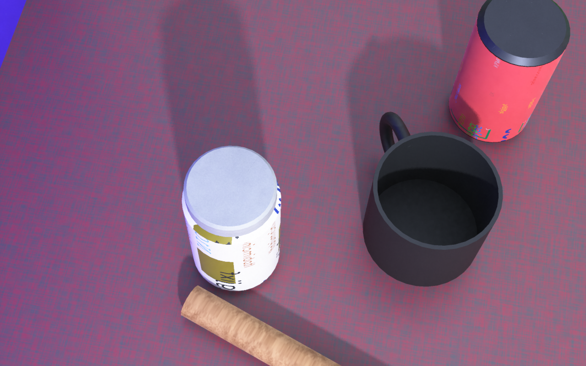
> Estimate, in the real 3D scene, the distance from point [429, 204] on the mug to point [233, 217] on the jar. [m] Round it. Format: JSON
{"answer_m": 0.2}
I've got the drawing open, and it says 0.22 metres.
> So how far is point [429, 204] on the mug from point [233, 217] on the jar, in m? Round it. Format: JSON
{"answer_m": 0.22}
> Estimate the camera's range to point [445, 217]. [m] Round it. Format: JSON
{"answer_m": 0.79}
